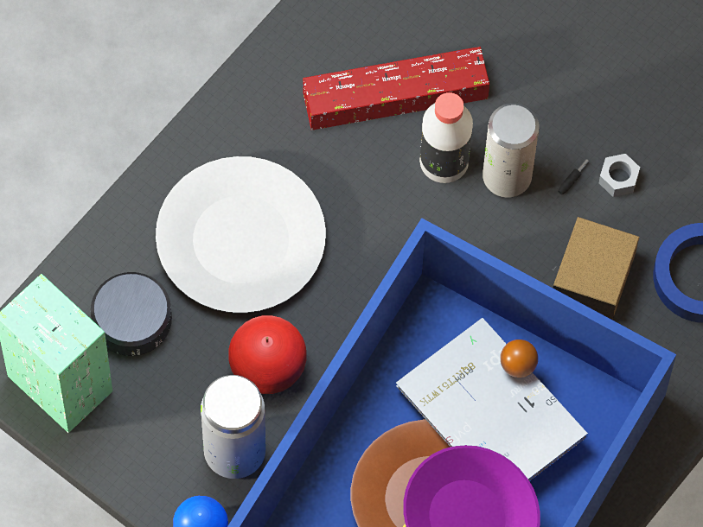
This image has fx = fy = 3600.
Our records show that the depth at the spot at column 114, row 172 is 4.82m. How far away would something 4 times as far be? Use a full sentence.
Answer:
That would be 19.28m.
